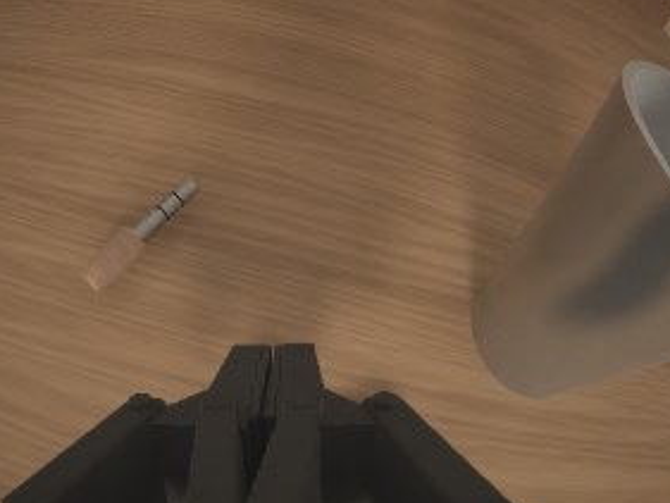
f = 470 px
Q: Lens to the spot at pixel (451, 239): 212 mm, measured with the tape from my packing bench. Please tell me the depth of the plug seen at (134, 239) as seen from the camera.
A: 163 mm
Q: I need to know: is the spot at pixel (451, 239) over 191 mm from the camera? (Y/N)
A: Y
